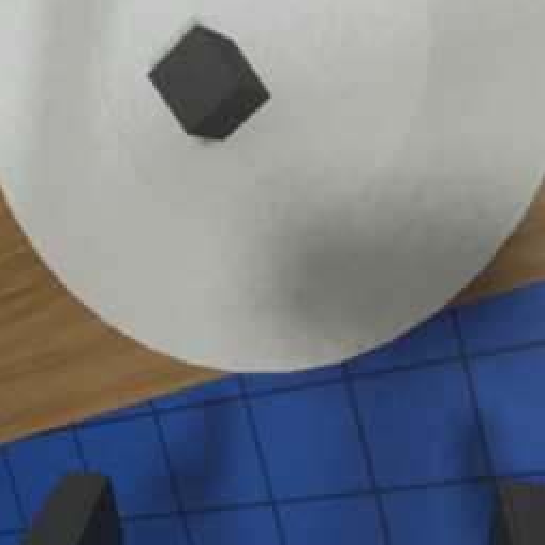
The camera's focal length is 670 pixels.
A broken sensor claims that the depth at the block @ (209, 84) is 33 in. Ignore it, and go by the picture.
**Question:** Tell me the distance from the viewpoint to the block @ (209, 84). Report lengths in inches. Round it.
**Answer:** Its depth is about 9 in.

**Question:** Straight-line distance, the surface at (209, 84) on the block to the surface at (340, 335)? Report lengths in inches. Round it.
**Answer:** About 4 in apart.

